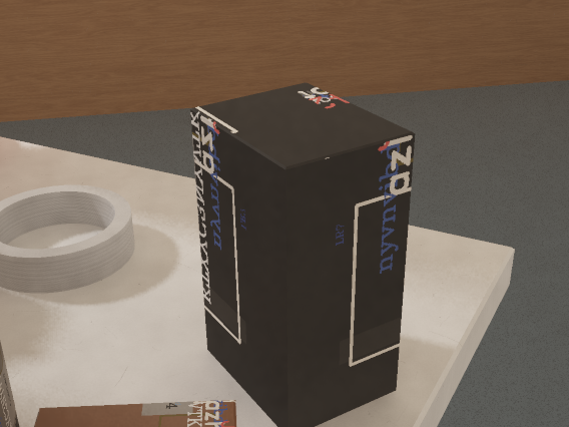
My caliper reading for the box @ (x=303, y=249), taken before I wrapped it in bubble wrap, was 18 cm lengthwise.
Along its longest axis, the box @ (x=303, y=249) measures 18 cm.
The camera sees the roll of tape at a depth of 54 cm.
